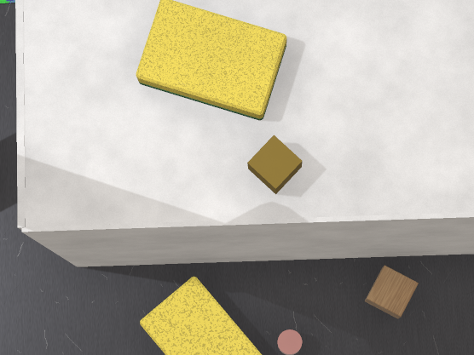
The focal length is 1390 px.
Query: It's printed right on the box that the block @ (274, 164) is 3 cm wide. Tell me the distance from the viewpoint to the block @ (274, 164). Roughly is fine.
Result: The distance between the lens and the block @ (274, 164) is 97 cm.
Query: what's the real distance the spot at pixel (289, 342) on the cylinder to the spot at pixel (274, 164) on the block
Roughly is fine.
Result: The spot at pixel (289, 342) on the cylinder and the spot at pixel (274, 164) on the block are 29 cm apart.
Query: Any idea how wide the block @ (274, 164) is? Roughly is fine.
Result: The width across the block @ (274, 164) works out to 3 cm.
